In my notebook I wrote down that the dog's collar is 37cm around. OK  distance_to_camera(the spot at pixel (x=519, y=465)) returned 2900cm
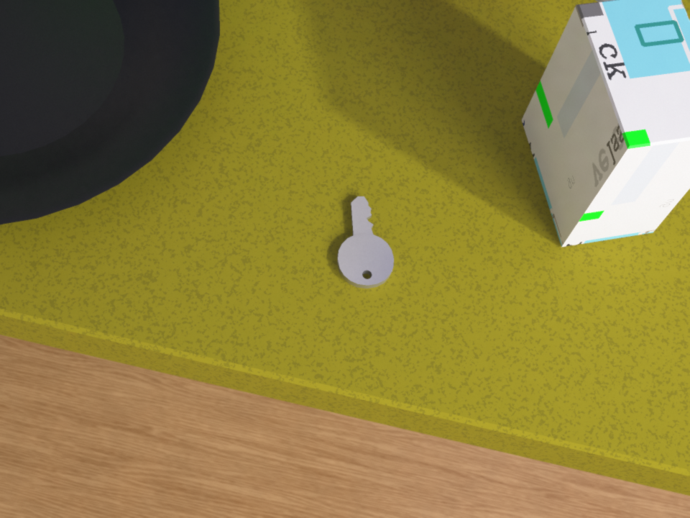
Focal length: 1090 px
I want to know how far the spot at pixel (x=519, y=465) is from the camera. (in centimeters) It looks closer to 140.9cm, so I'd double-check that 2900cm.
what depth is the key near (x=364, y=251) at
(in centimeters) 45.8cm
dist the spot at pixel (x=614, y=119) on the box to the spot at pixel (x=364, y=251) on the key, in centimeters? 11.7cm
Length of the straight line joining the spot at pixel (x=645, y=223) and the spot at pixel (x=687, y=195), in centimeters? 3.7cm
